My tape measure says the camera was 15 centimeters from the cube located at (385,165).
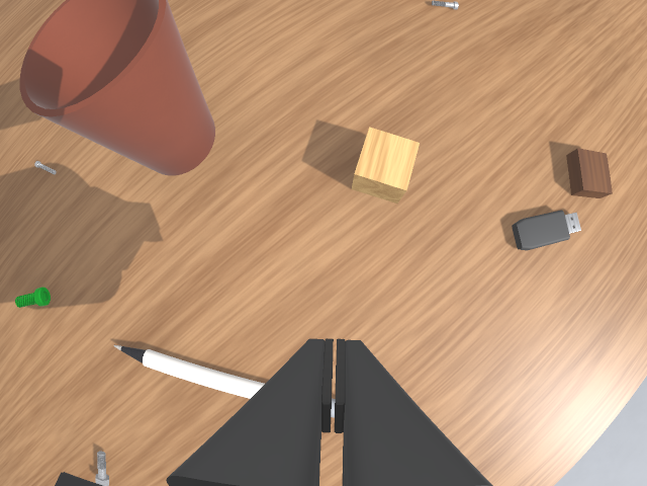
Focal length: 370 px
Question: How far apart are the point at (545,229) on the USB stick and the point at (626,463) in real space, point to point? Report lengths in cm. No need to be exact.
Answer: 38 centimeters

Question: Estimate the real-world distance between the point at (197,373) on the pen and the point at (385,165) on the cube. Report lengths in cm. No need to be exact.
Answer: 12 centimeters

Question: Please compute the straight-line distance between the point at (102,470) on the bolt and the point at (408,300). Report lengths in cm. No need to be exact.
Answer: 18 centimeters

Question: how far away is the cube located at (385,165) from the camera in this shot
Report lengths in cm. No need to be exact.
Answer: 15 centimeters

